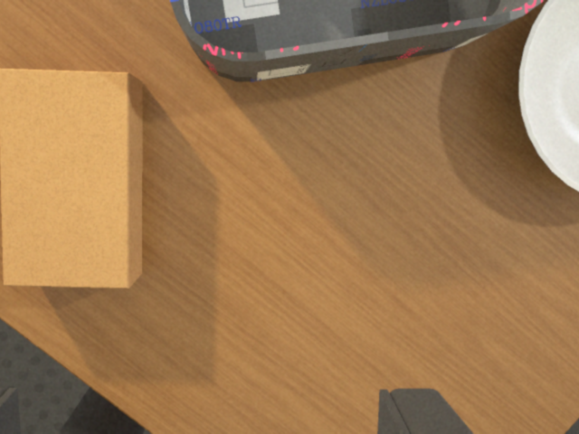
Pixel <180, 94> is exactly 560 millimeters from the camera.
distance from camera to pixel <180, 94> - 560 millimeters.
